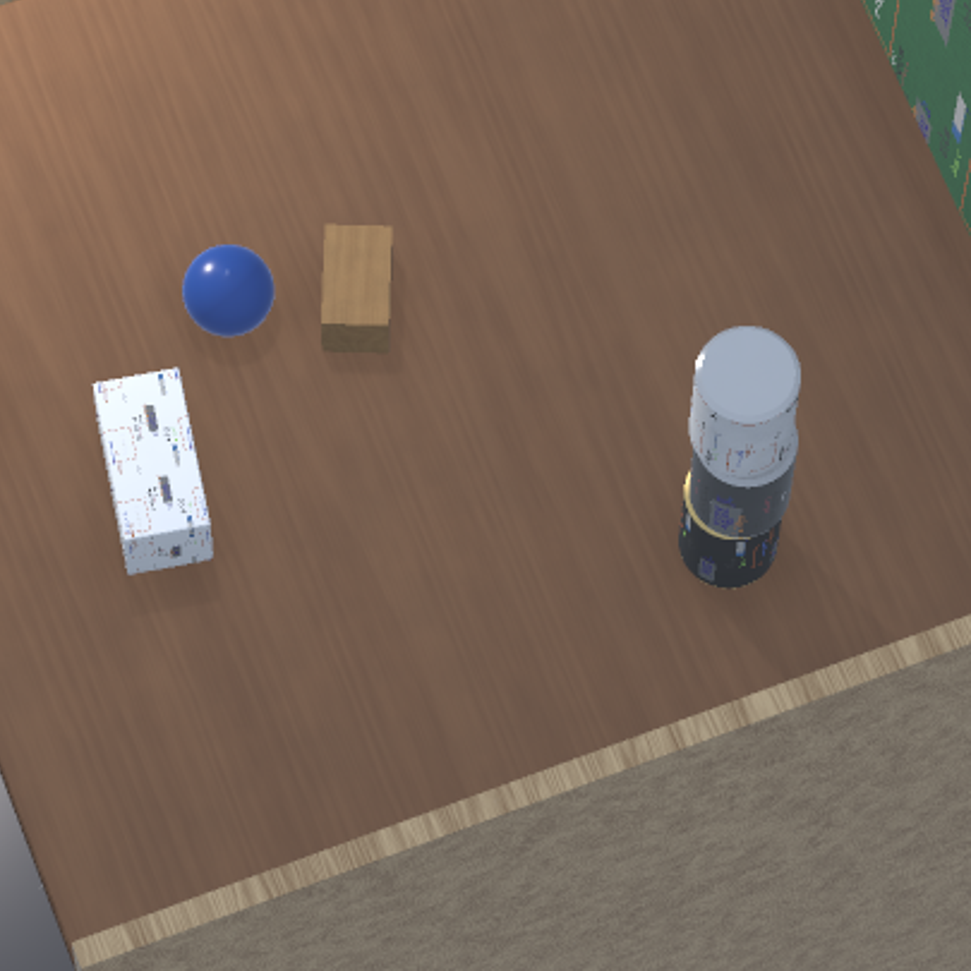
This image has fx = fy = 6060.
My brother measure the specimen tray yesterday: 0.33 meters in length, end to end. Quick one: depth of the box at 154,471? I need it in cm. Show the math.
True size ≈ 14.4 cm
Edges: (135, 377), (172, 566)
Apparent size = sqrt((172 - 135)^2 + (566 - 377)^2) = 193 px
Distance = focal length * true size / apparent size = 6060 * 14.4 / 193 = 452.1 cm
